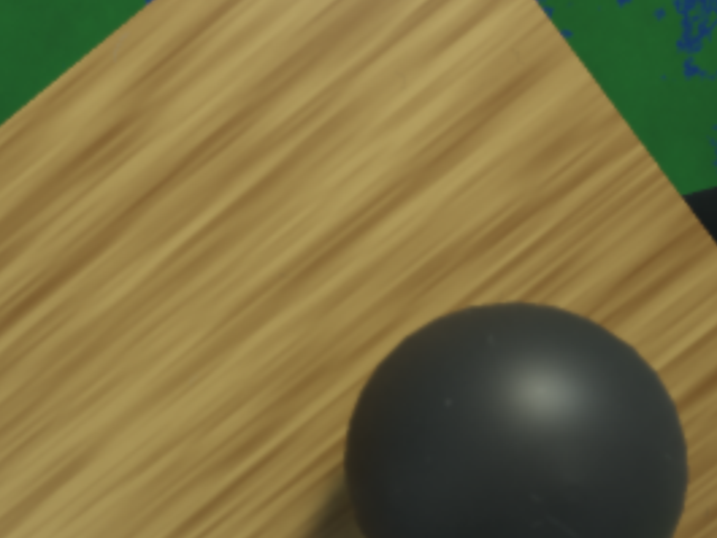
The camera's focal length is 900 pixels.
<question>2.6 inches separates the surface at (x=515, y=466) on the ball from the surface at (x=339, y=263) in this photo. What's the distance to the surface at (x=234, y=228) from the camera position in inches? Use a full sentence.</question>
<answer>The surface at (x=234, y=228) has a depth from the camera of 7.2 inches.</answer>
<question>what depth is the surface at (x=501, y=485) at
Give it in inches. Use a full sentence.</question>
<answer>The surface at (x=501, y=485) is at a depth of 5.2 inches.</answer>
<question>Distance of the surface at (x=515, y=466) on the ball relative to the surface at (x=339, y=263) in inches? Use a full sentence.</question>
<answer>From the surface at (x=515, y=466) on the ball to the surface at (x=339, y=263) it is 2.6 inches.</answer>
